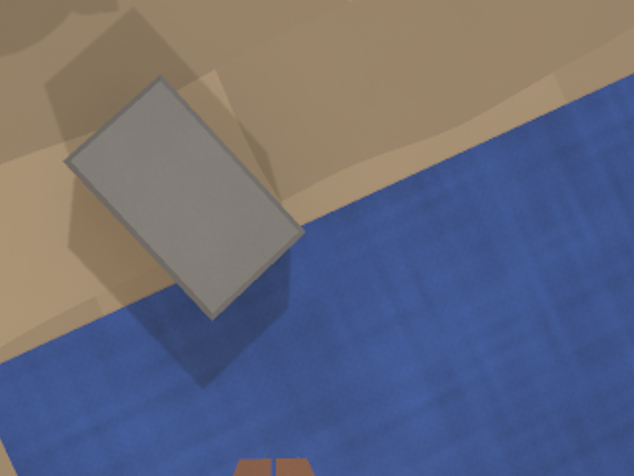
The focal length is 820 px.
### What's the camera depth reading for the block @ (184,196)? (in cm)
20.5 cm

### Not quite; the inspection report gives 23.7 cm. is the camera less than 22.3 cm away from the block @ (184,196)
No

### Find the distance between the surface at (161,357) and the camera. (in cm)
26.5 cm

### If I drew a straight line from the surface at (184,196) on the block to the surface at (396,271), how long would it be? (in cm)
8.2 cm

